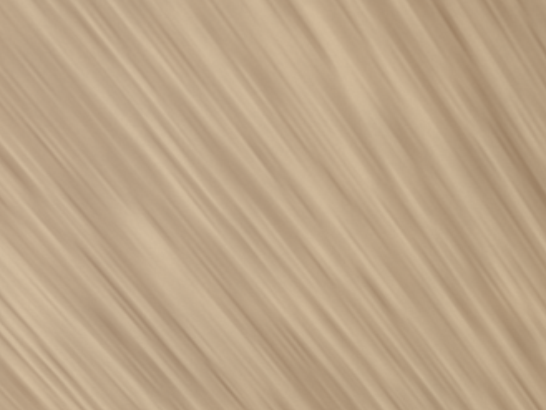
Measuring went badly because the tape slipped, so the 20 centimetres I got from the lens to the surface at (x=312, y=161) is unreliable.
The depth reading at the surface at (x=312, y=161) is 22.8 centimetres.
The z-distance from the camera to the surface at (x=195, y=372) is 25.1 centimetres.
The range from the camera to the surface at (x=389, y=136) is 22.5 centimetres.
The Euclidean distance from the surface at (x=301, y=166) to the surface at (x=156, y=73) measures 4.2 centimetres.
